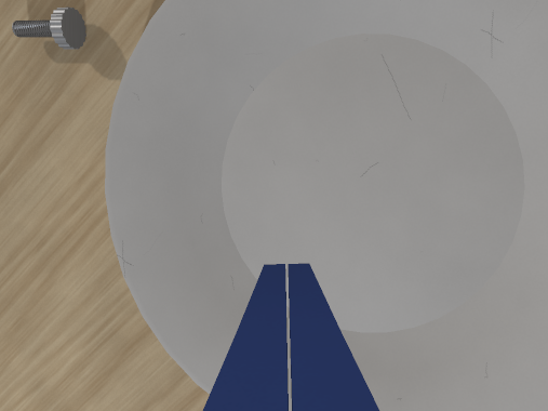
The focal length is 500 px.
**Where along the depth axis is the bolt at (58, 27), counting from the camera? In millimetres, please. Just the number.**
235

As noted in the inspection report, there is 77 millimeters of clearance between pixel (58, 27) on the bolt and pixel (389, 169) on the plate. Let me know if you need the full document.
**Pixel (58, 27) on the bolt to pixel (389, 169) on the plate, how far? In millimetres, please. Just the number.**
77

